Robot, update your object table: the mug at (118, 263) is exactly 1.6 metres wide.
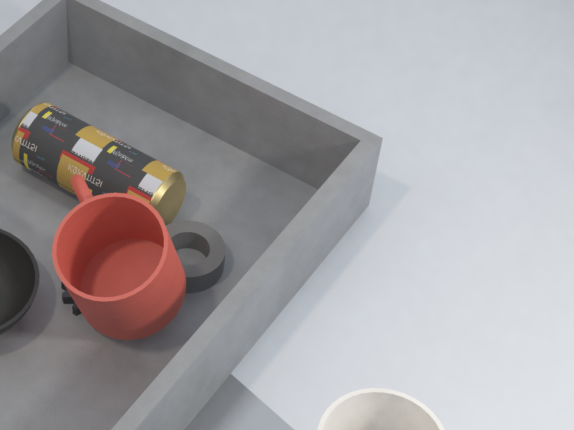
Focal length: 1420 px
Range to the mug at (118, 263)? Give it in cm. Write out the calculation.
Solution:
1.6 metres can't be right, so I'll go by the picture.
Physical span ≈ 10.0 cm
Endpoints: (53, 244), (185, 282)
Span in pixels = √((185 - 53)² + (282 - 244)²) = 137 px
Depth = focal length · physical span / span in pixels = 1420 · 10.0 / 137 = 103.6 cm
